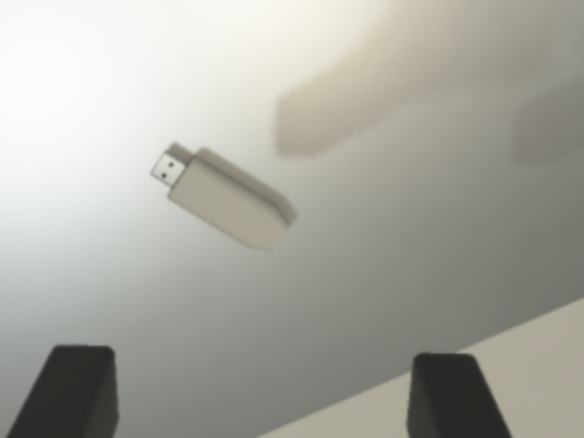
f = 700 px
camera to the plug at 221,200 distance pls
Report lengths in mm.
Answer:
182
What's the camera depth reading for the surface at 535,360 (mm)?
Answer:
214
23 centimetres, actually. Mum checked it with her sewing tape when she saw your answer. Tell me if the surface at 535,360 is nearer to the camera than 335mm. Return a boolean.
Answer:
True
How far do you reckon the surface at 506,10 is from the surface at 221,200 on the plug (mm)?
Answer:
92
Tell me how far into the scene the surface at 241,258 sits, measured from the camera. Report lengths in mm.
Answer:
213
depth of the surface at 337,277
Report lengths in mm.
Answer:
216
